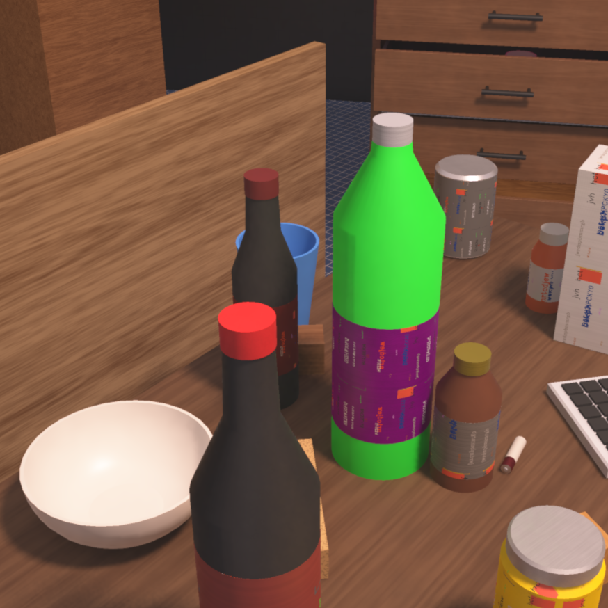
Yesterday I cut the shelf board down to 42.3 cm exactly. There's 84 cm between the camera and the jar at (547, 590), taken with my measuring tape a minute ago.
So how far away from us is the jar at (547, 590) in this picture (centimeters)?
The answer is 84 cm.

